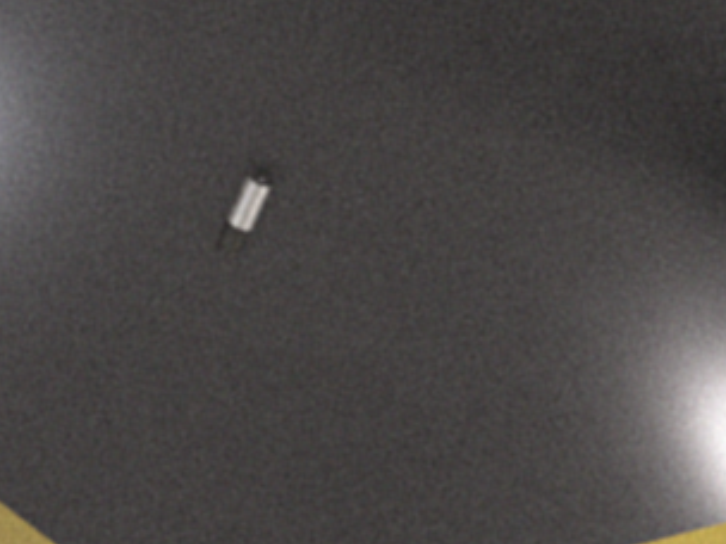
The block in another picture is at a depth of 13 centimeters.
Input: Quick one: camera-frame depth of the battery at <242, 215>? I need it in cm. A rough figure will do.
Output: The depth is 37 centimeters.
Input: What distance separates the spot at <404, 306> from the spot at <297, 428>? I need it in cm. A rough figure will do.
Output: Somewhere around 13 centimeters.
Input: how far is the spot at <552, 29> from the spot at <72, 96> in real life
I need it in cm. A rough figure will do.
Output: 24 centimeters
